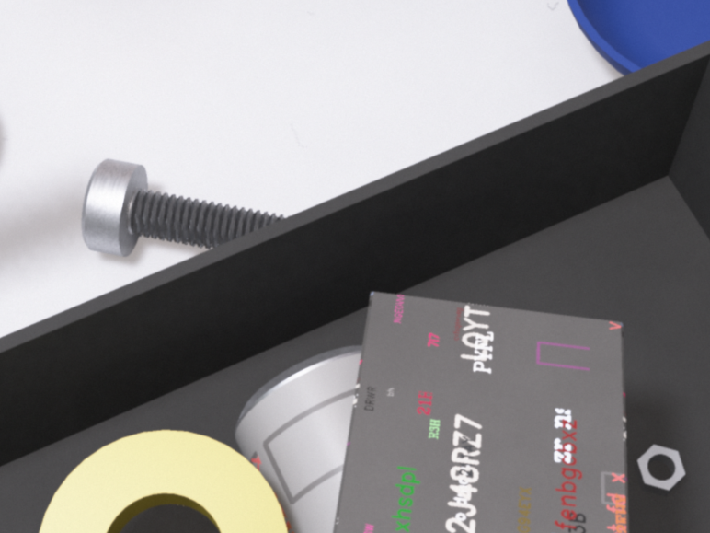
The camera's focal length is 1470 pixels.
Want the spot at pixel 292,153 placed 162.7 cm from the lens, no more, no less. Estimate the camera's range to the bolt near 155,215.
Approximately 47.1 cm.
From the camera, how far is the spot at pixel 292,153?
Looks like 50.3 cm.
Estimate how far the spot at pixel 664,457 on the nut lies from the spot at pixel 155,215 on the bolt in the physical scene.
Straight line: 17.7 cm.
